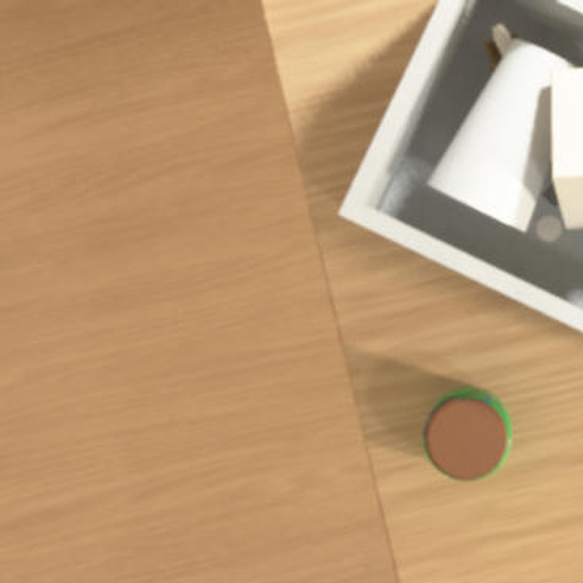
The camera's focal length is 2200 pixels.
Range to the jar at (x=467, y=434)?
Roughly 1.51m.

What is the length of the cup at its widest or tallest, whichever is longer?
Roughly 0.11m.

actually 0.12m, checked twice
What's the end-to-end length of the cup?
0.12m.

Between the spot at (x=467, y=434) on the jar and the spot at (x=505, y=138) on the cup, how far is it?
Roughly 0.21m.

